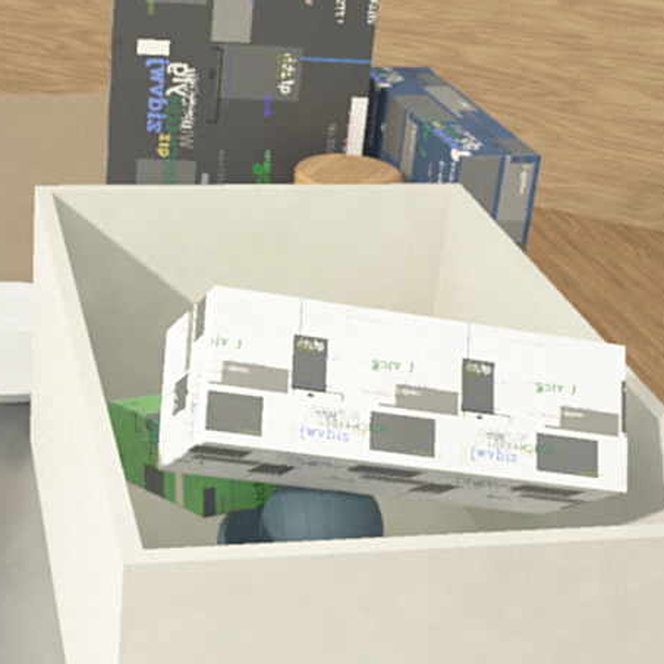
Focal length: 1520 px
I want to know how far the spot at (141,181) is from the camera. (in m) Close to 1.11 meters.
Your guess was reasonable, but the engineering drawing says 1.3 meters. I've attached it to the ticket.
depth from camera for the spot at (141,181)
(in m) 1.3 meters from the camera.
